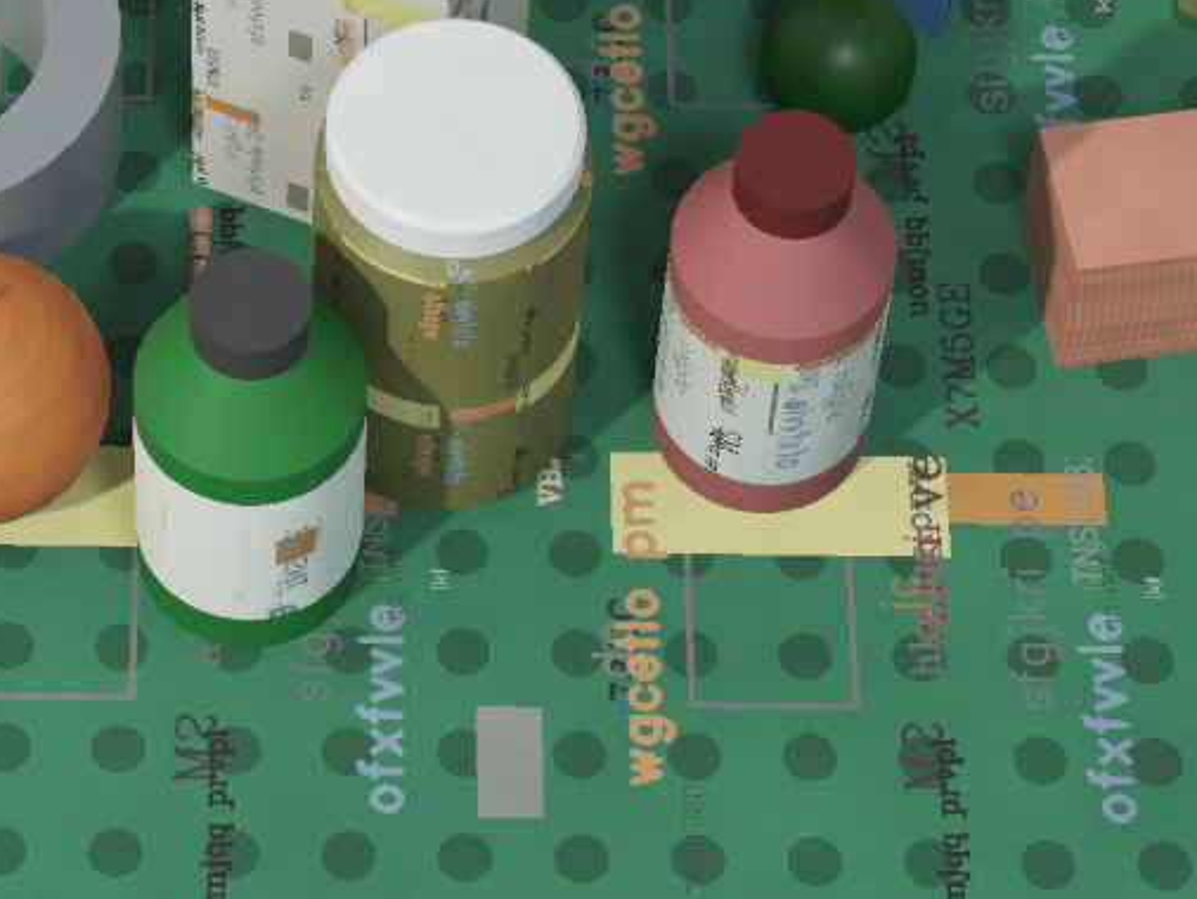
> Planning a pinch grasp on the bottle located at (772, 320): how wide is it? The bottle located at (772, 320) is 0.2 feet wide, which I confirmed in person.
The stated value is 0.2 feet.
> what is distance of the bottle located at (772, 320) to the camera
Depth: 5.2 feet.
